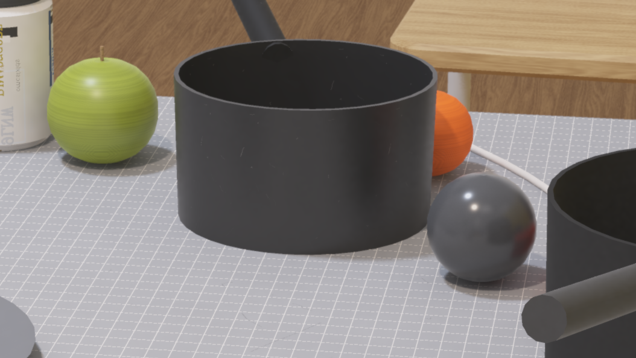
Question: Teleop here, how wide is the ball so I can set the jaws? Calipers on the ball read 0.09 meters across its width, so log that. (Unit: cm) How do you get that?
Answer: Real span = 9.0 cm (given)
Answer: 9.0 cm
